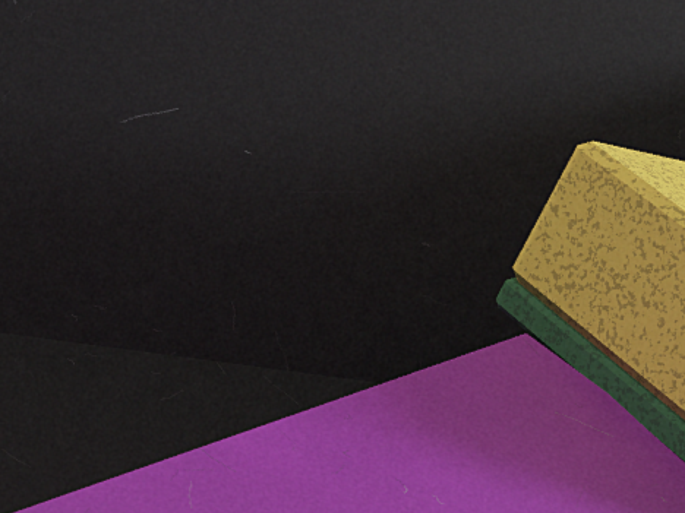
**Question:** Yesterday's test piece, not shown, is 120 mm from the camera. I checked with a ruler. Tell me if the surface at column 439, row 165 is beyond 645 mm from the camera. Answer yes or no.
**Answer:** no

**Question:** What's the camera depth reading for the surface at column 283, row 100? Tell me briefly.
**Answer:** 430 mm or so.

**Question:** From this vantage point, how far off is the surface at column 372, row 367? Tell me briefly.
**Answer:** Somewhere near 473 mm.

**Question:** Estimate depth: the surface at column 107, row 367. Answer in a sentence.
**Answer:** It's roughly 446 mm from the lens.

